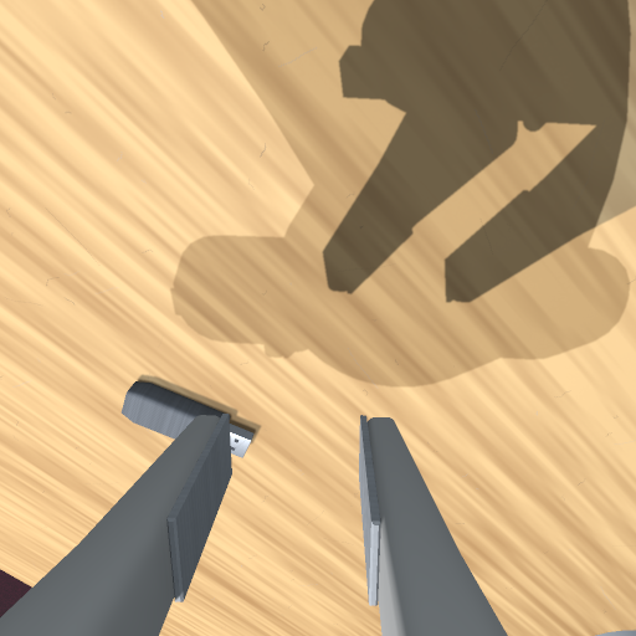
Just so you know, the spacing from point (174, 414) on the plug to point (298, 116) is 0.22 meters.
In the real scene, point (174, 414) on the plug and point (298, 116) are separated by 0.22 meters, point to point.
